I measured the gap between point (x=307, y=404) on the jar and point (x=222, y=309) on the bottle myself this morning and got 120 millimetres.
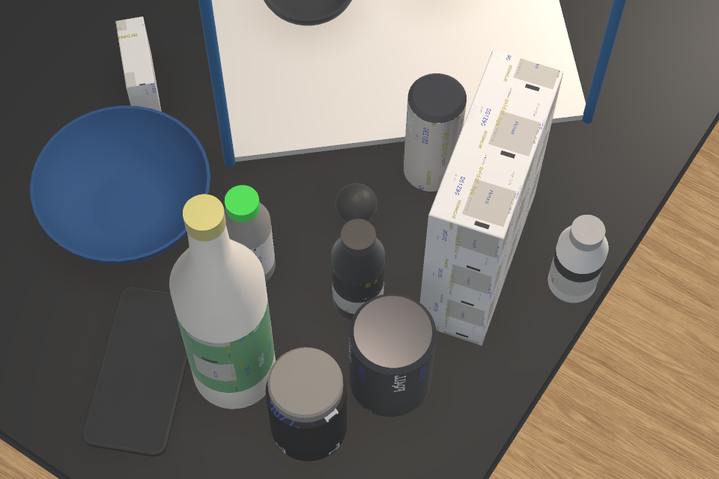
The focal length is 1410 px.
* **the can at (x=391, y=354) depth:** 1182 millimetres
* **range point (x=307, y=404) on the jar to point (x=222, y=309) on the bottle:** 120 millimetres
